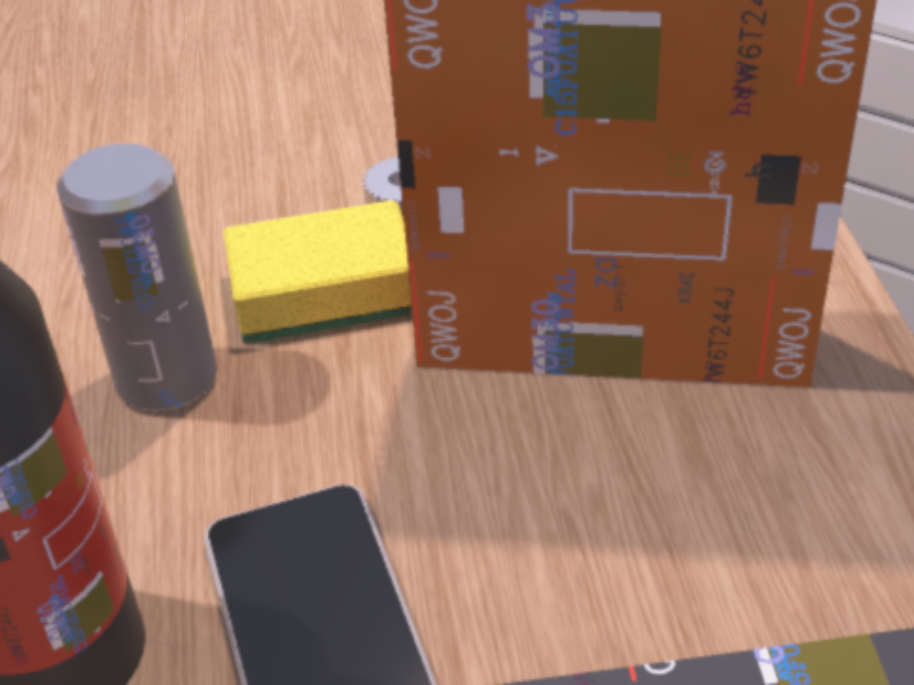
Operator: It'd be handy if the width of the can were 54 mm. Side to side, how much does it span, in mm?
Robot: 51 mm.
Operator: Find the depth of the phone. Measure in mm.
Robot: 589 mm.
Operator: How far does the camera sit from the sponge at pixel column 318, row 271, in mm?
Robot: 733 mm.
